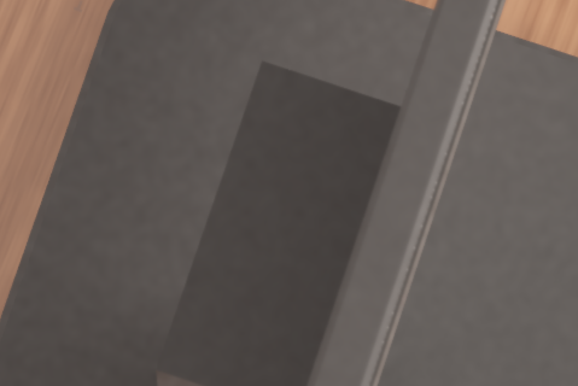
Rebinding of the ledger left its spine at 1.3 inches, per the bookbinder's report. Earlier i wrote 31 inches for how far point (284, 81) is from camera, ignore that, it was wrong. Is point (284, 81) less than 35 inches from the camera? yes
